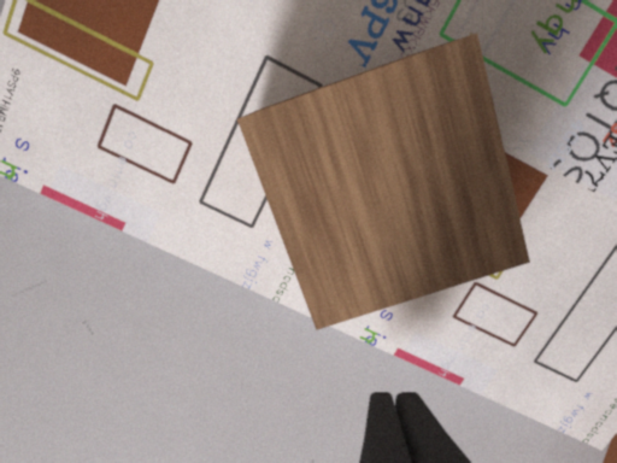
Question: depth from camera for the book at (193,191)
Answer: 0.118 m

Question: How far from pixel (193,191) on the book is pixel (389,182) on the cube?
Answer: 0.056 m

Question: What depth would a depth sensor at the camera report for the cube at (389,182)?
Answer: 0.079 m

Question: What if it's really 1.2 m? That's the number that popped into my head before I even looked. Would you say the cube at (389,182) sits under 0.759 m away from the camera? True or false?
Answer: true

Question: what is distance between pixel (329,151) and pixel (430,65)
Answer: 0.02 m

